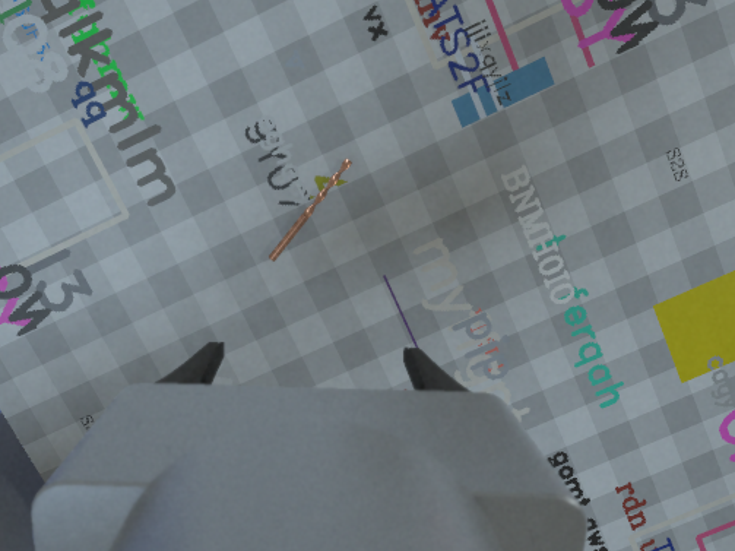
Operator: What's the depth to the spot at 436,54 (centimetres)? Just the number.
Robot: 21.9
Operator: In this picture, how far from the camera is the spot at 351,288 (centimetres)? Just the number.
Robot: 24.2
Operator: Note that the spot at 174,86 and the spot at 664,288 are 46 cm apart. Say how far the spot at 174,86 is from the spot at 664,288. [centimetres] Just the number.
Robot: 46
